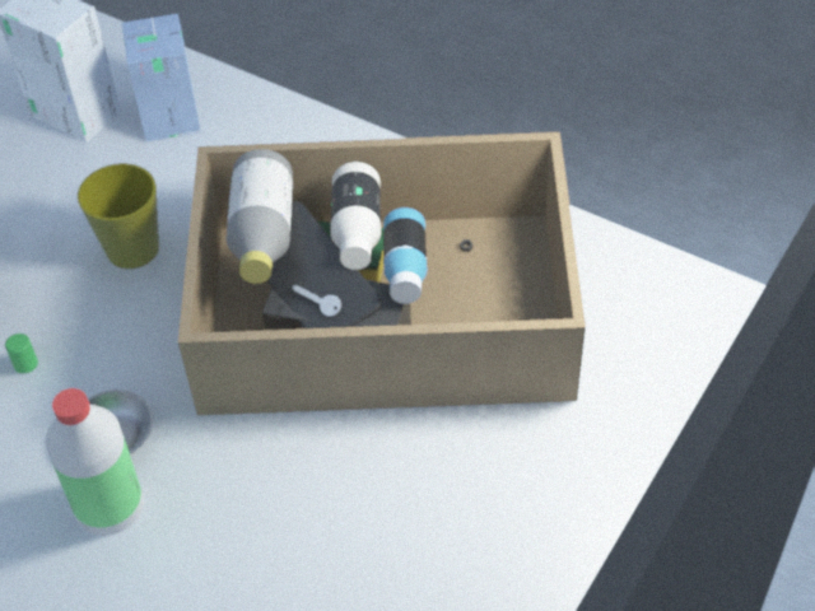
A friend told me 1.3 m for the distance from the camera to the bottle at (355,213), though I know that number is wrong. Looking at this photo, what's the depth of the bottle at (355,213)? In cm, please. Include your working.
True size ≈ 4.8 cm
Edge pixels: (331, 216), (380, 216)
Size in pixels = 380 - 331 = 49 px
Focal length ≈ 1370 px
Distance = focal length × true size / size in pixels = 1370 × 4.8 / 49 = 134.2 cm
